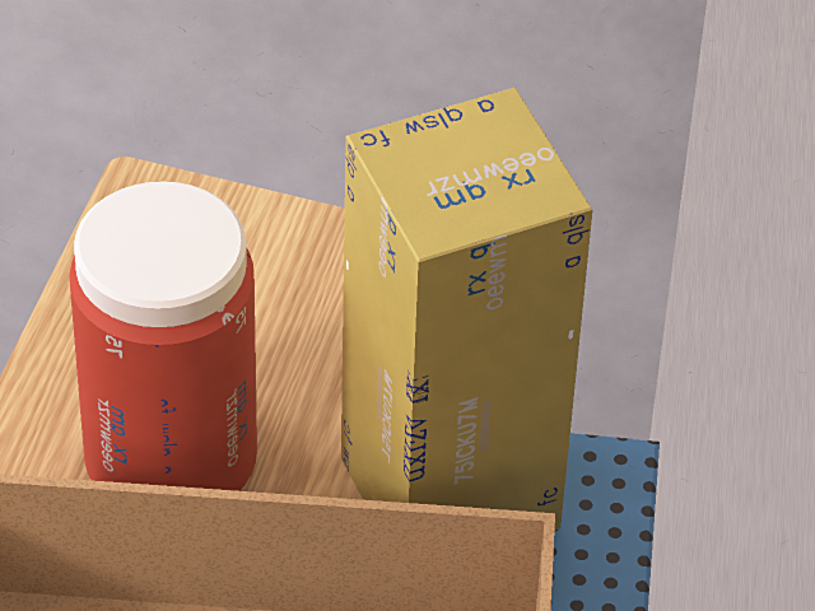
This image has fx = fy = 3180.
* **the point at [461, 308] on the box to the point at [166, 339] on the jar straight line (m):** 0.122
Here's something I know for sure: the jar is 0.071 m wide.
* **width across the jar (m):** 0.071
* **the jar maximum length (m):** 0.126
